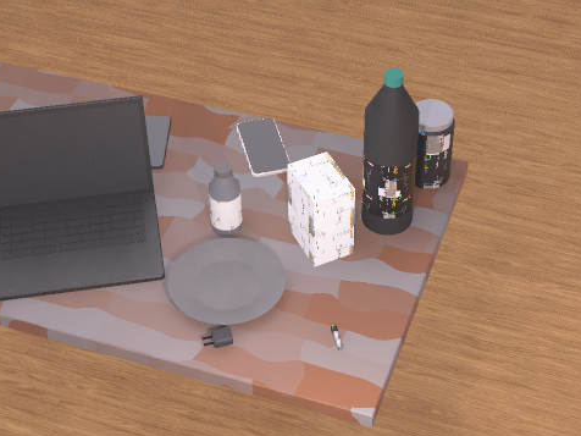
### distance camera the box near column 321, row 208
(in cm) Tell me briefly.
Around 202 cm.

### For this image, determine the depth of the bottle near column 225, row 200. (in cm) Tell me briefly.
I'd estimate 210 cm.

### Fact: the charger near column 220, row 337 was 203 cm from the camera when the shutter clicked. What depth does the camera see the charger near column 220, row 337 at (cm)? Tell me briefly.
Using the given value, 203 cm.

